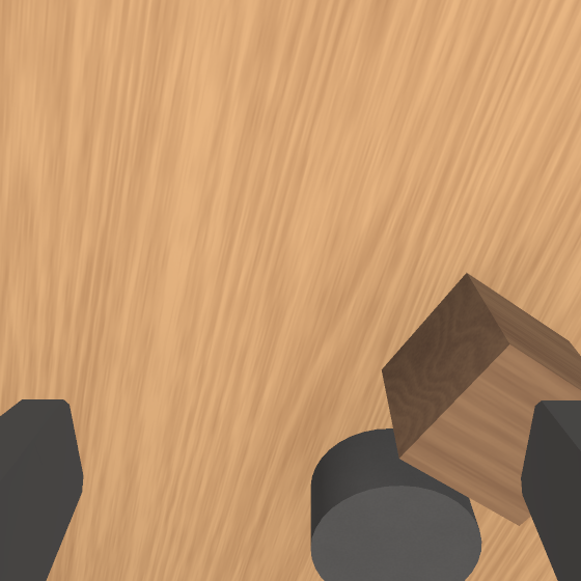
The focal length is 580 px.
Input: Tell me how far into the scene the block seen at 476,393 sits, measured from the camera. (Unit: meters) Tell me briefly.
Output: Depth: 0.148 m.
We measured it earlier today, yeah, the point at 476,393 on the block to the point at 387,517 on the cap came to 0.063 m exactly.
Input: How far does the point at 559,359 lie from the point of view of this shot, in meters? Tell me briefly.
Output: The camera is 0.16 m from the point at 559,359.
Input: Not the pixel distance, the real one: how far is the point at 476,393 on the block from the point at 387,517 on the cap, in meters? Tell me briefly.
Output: Straight line: 0.063 m.
